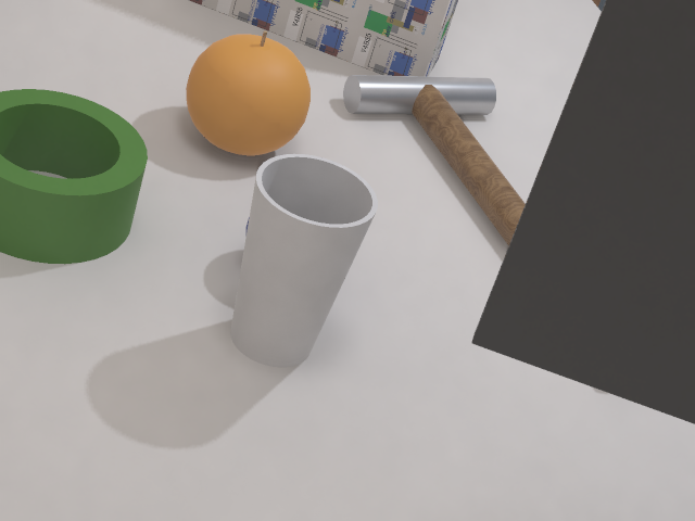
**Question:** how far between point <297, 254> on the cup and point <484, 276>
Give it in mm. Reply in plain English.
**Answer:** I'd say 214 millimeters.

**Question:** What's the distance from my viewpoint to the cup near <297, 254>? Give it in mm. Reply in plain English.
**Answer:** About 896 millimeters.

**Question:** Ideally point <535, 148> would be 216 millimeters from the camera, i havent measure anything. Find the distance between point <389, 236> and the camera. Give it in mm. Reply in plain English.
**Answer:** Maybe 1086 millimeters.

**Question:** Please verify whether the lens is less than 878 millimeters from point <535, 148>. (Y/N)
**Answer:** N

